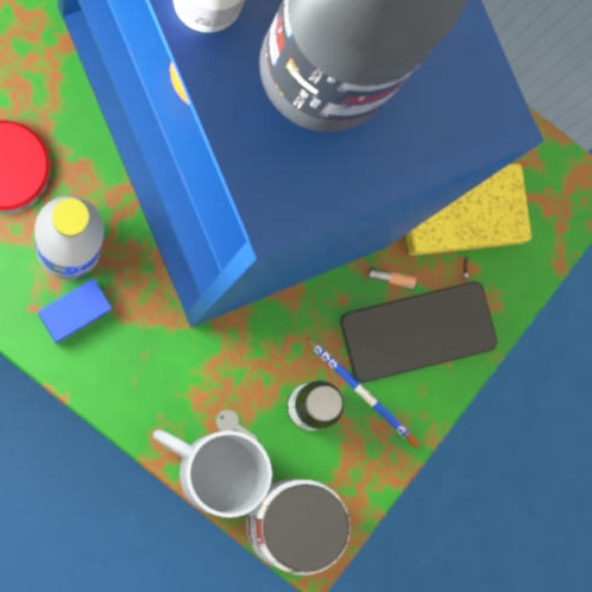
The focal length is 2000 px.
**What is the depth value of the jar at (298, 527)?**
About 175 centimetres.

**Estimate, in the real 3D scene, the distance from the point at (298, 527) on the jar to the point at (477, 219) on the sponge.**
That's roughly 34 centimetres.

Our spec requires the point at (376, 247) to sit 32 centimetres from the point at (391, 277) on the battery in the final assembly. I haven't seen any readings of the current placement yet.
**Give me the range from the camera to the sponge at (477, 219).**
188 centimetres or so.

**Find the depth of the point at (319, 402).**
I'd estimate 177 centimetres.

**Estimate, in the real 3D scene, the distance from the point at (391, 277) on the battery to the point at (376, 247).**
Roughly 8 centimetres in a straight line.

